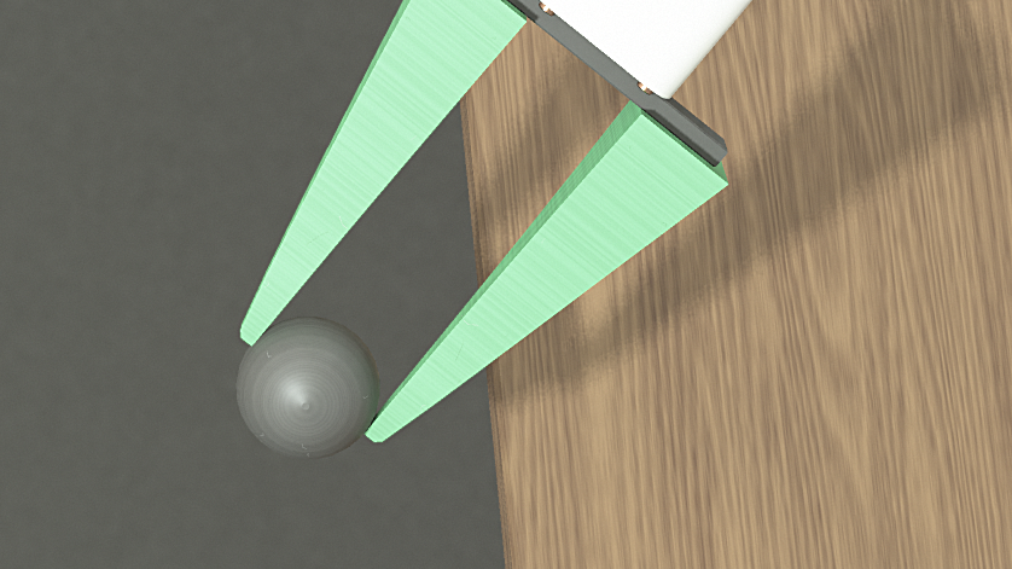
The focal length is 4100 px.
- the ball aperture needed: 0.039 meters
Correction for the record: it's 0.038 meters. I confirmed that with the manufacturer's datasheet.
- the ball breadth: 0.038 meters
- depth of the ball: 1.093 meters
